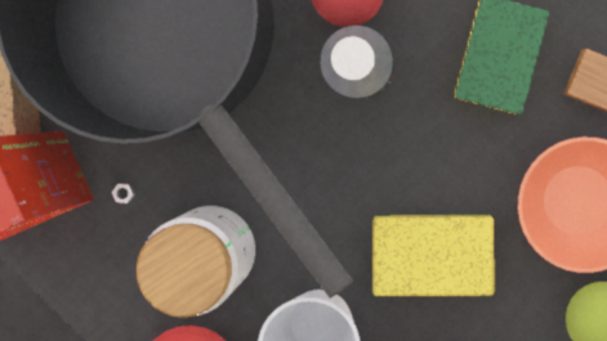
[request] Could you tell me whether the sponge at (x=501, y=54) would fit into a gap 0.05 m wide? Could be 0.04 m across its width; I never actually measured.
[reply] No
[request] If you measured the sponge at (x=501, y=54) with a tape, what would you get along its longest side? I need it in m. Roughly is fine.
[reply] 0.09 m
